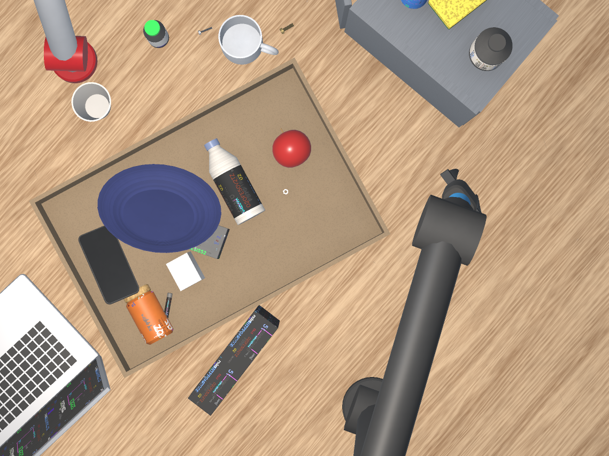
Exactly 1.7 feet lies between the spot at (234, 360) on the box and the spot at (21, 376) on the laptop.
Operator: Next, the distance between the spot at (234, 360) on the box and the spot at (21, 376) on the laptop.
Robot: 1.7 feet.
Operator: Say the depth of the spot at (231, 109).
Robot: 9.7 feet.
